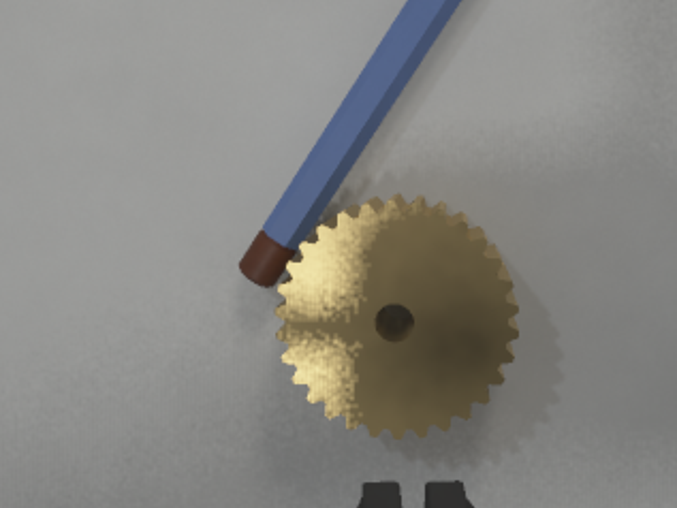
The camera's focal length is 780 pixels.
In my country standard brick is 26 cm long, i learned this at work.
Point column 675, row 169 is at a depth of 18.4 cm.
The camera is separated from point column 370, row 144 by 19.4 cm.
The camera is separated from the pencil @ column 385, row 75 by 18.1 cm.
